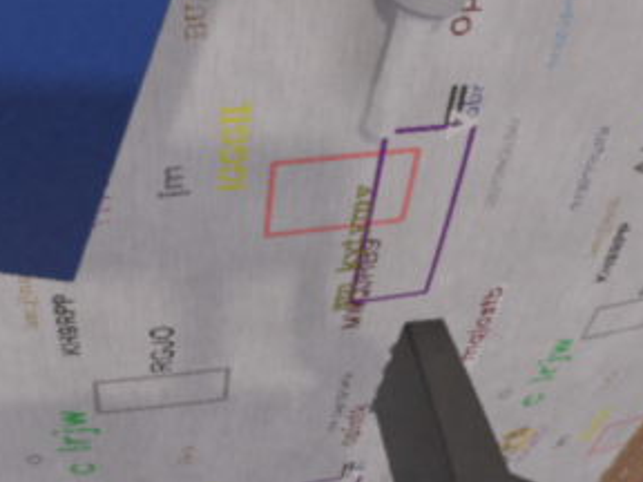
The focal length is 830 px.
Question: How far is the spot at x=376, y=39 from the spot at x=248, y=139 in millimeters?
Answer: ~49 mm.

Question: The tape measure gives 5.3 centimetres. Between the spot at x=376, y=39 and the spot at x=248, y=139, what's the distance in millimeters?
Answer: 53 mm.

